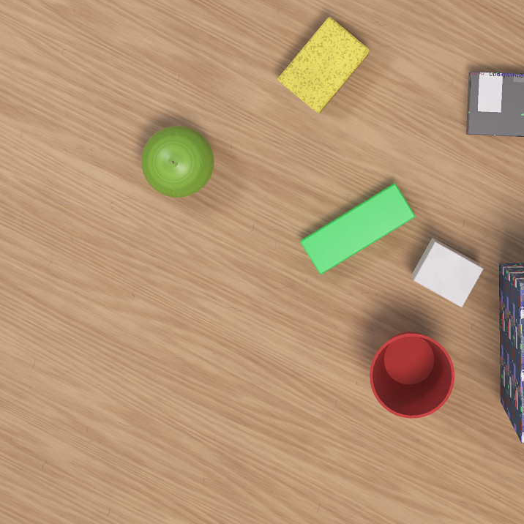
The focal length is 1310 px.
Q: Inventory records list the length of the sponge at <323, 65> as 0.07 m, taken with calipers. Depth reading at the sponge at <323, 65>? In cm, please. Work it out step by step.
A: True span ≈ 7.0 cm (from the question)
Endpoints: (298, 96), (350, 33)
Span in pixels = √((350 − 298)² + (96 − 33)²) = 82 px
Depth = focal length × true span ÷ span in pixels = 1310 × 7.0 ÷ 82 = 111.8 cm
